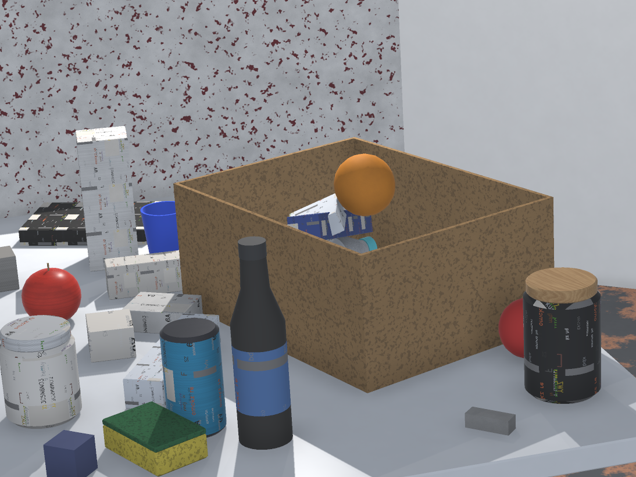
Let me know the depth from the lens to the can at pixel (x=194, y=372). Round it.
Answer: roughly 1.9 metres
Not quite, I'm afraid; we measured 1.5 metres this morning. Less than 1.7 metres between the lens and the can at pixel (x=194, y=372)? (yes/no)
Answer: yes
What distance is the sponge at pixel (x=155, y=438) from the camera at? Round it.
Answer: roughly 1.5 metres
